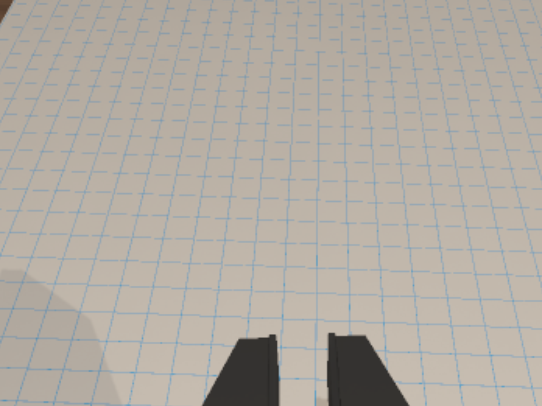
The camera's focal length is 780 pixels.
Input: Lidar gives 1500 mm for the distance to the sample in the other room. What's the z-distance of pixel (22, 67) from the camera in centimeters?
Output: 30.5cm
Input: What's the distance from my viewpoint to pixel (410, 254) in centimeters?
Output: 23.8cm
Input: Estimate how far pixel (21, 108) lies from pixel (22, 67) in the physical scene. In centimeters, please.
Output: 2.6cm
